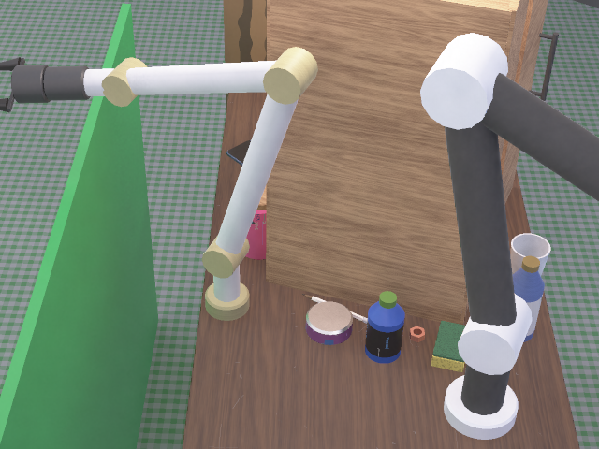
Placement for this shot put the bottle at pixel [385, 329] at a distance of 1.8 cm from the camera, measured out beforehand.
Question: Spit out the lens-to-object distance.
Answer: About 1.83 metres, going by the photo. Is 1.8 cm a typo?

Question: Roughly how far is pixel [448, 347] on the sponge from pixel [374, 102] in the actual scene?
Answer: 0.46 metres.

